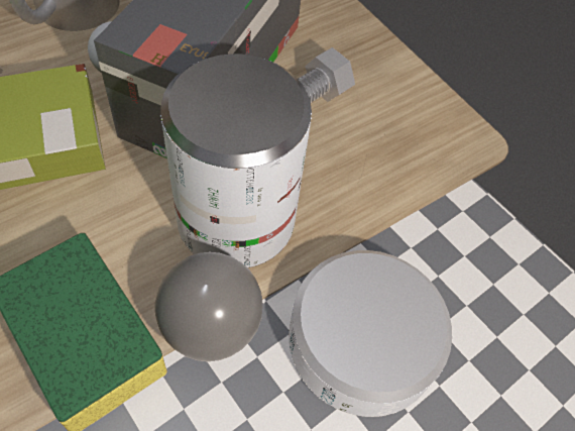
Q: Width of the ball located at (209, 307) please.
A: About 2.1 inches.
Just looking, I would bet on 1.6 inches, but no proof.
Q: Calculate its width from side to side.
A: 2.1 inches, roughly.
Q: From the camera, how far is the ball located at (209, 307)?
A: Somewhere near 11.6 inches.
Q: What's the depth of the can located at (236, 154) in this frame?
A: I'd say 11 inches.
